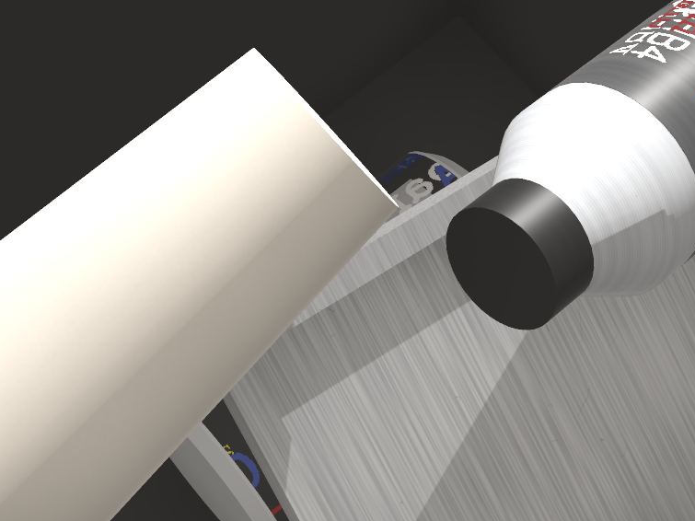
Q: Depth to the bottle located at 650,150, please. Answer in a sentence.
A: In camera coordinates, the bottle located at 650,150 has a depth of 0.474 meters.
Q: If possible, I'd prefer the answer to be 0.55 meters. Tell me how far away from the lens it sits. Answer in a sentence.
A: Relative to the camera, the bottle located at 650,150 sits at a depth of 0.474 meters.
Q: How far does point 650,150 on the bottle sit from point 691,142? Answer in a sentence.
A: A string stretched from point 650,150 on the bottle to point 691,142 would measure 0.012 meters.
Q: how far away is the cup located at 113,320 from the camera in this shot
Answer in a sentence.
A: The range from the camera to the cup located at 113,320 is 0.457 meters.
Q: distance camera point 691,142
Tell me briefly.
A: The camera depth at point 691,142 is 0.48 meters.
